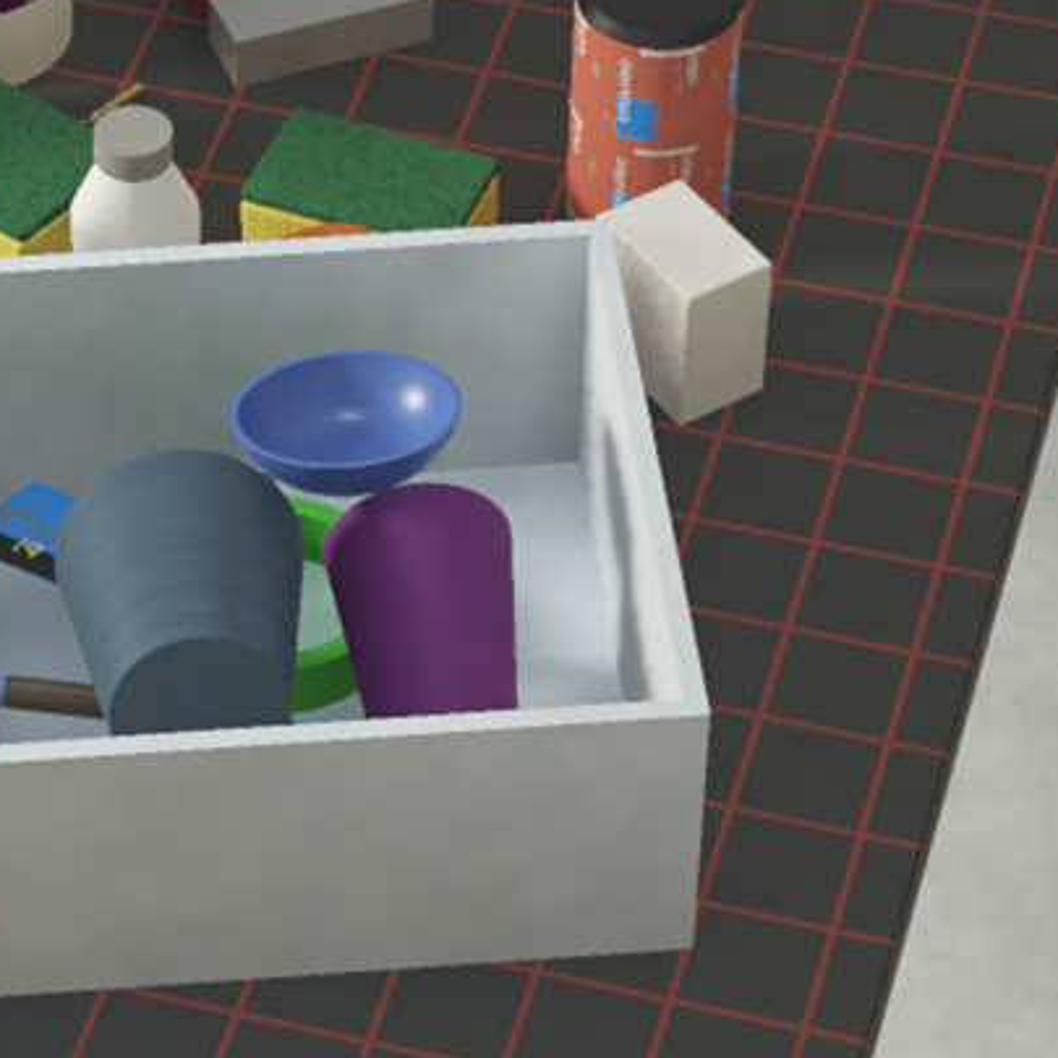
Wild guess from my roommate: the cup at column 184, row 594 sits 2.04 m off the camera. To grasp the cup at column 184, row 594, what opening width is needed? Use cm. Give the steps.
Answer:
Distance ≈ 189.7 cm
Edges: (62, 599), (302, 583)
Size in the image = √((302 - 62)² + (599 - 583)²) = 241 px
Focal length ≈ 5320 px
Physical size = distance × size in the image / focal length = 189.7 × 241 / 5320 = 8.6 cm
